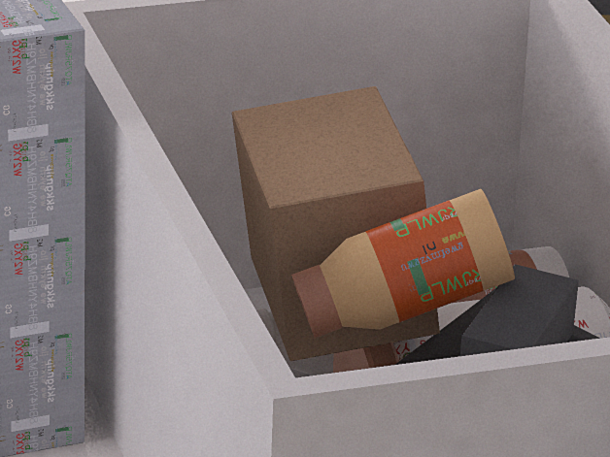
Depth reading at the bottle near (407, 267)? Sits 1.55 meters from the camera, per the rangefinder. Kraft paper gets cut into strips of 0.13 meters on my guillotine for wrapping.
1.55 meters.
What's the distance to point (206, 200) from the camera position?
1.8 meters.
